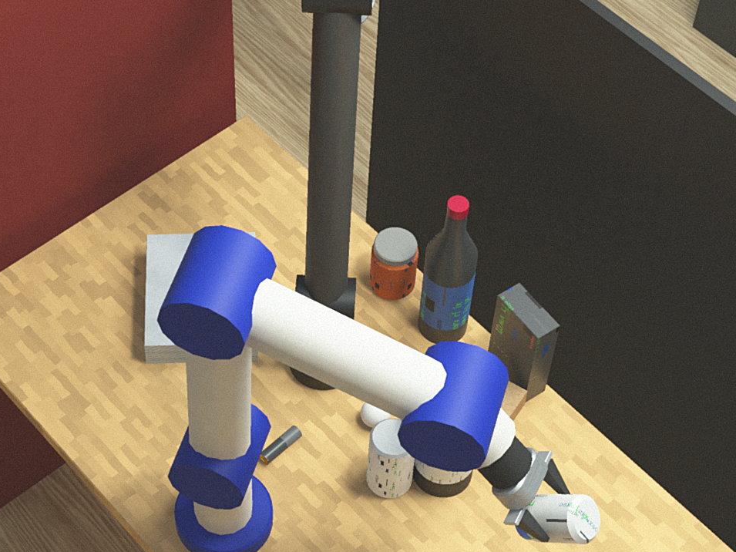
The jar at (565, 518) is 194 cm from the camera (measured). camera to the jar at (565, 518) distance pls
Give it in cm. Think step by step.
Depth = 194.0 cm (from the question)
So the depth is 194.0 cm.
